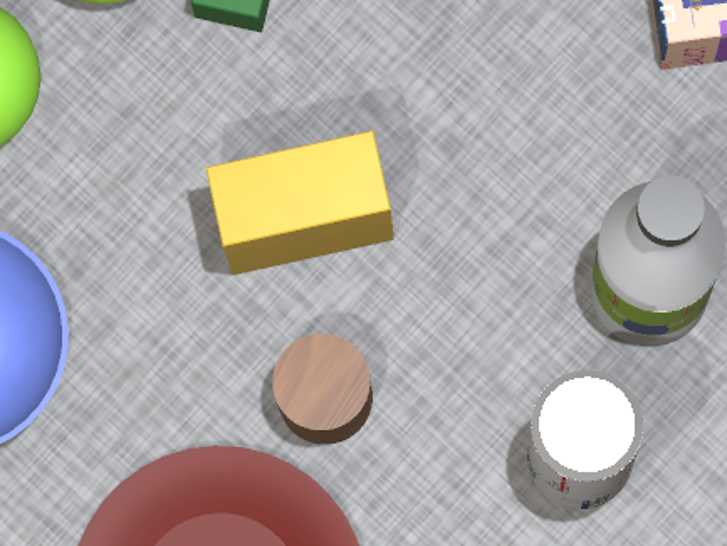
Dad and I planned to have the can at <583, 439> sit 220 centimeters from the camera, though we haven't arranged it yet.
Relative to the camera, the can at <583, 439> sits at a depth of 199 centimeters.
